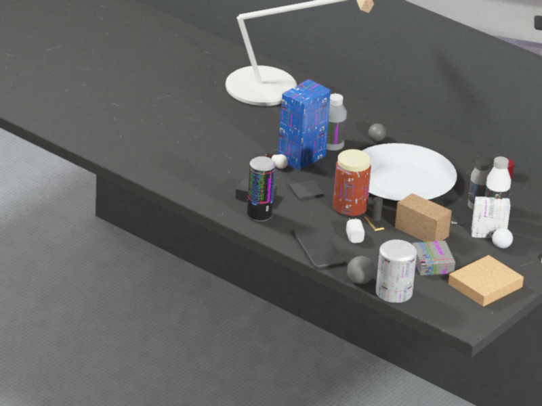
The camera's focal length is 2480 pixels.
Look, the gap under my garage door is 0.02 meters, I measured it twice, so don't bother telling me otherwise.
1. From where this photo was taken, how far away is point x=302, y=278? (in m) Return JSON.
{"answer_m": 6.39}
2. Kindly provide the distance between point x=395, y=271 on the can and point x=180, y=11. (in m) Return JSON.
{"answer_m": 1.52}
